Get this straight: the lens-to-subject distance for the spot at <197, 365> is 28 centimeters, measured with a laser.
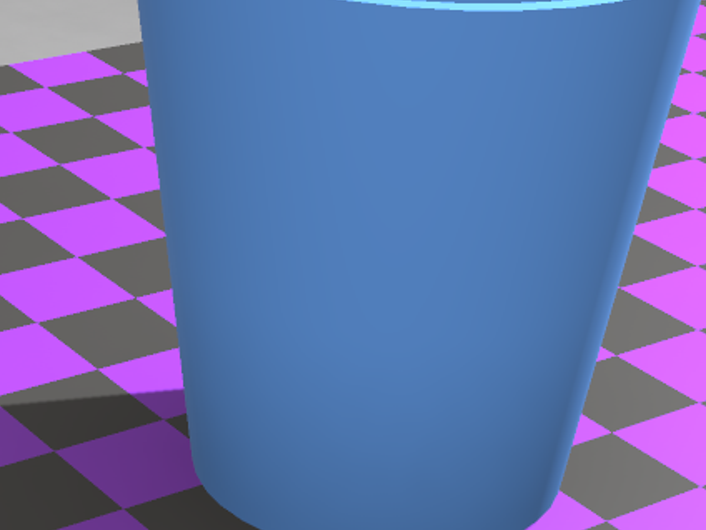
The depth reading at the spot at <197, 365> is 28 centimeters.
